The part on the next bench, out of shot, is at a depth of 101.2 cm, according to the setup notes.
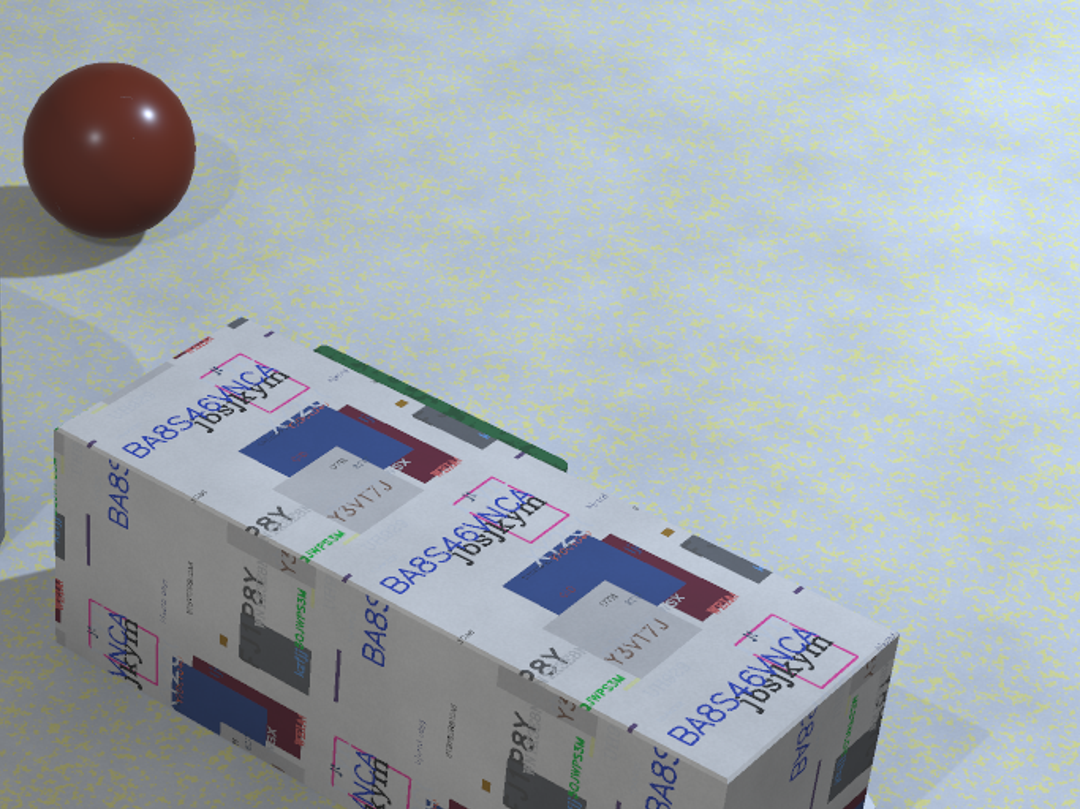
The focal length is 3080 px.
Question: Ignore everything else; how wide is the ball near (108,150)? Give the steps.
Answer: Depth ≈ 96.5 cm
Endpoints: (47, 211), (170, 88)
Apparent span = √((170 - 47)² + (211 - 88)²) = 174 px
Actual span = depth × apparent span / focal length = 96.5 × 174 / 3080 = 5.5 cm
